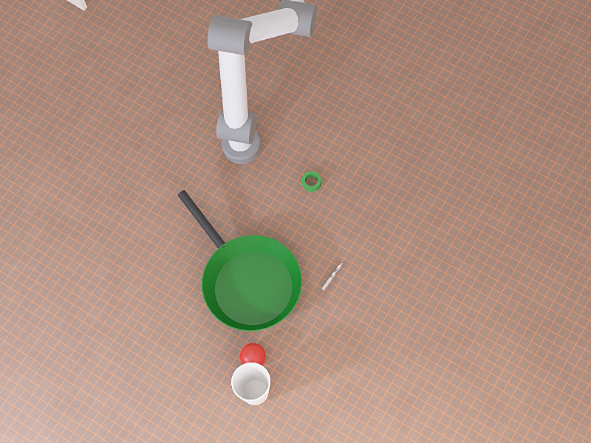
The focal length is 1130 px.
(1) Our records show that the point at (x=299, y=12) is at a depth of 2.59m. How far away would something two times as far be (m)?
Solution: 5.18m
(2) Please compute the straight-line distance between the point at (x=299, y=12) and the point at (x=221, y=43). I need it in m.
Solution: Around 0.23m
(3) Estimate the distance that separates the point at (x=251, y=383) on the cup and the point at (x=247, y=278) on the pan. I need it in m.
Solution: Around 0.26m
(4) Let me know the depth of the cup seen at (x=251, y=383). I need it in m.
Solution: Around 2.63m
